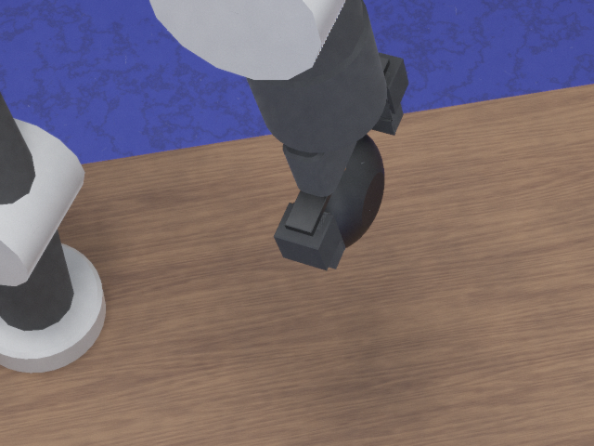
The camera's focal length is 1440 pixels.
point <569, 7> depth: 2.6 m
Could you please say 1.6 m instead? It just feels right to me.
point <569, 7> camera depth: 2.6 m
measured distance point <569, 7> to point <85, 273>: 1.6 m
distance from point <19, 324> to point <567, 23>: 1.6 m
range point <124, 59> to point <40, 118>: 0.2 m
